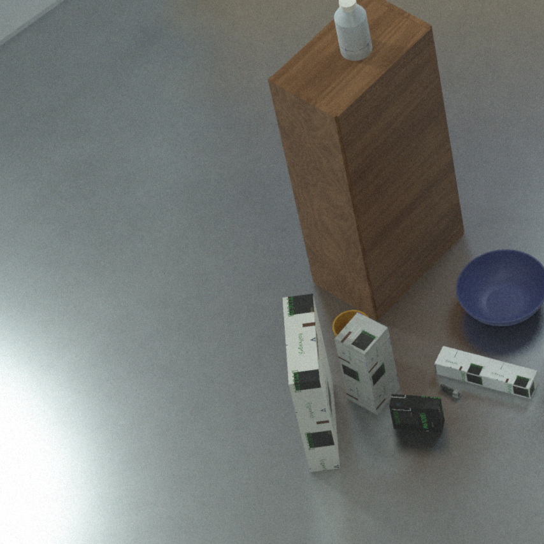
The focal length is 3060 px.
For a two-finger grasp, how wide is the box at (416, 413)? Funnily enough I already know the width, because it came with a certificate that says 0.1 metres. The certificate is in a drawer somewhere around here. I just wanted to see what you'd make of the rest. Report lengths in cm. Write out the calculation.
True span = 10.0 cm, as given
So the width is 10.0 cm.
